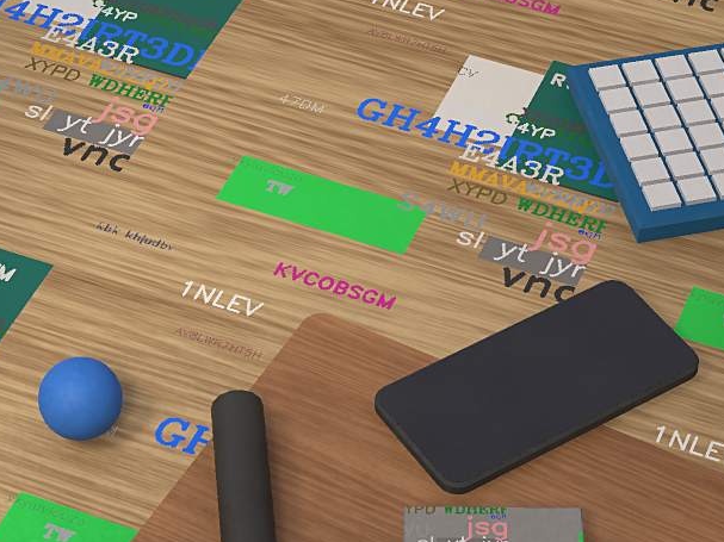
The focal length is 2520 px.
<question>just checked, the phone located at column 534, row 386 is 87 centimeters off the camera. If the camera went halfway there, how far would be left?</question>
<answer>43.5 centimeters</answer>
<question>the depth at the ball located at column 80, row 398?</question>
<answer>84 centimeters</answer>
